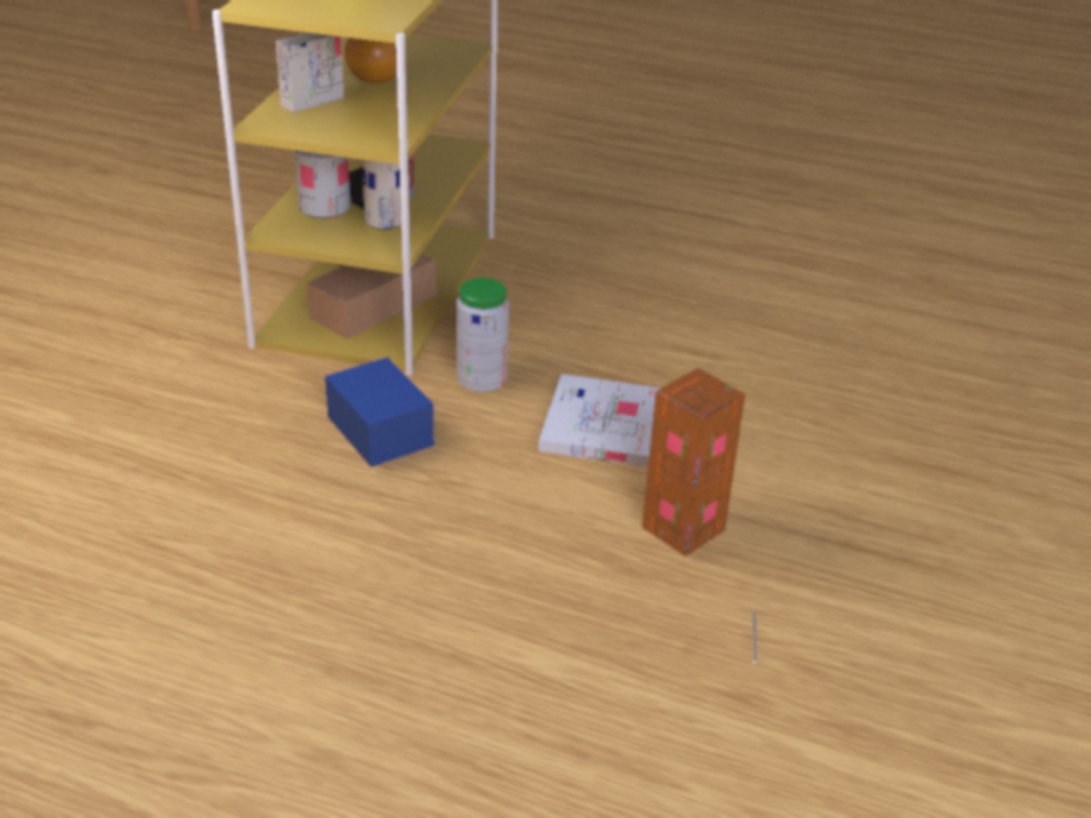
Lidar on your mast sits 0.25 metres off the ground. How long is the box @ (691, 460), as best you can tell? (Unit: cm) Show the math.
Depth ≈ 153.1 cm
Edge pixels: (677, 551), (703, 371)
Size in the image = √((703 − 677)² + (551 − 371)²) = 182 px
Focal length ≈ 1340 px
Actual size = depth × size in the image / focal length = 153.1 × 182 / 1340 = 20.8 cm
